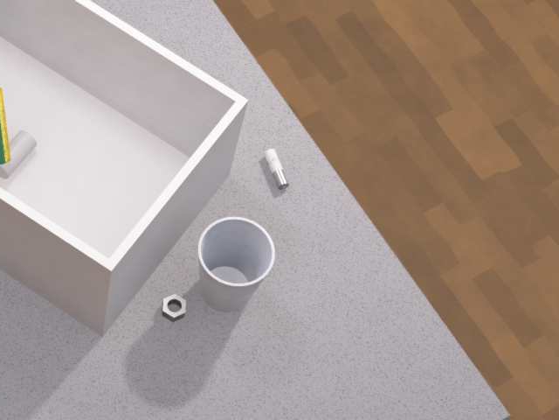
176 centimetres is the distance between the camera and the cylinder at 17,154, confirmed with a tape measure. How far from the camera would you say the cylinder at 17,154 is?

176 centimetres.

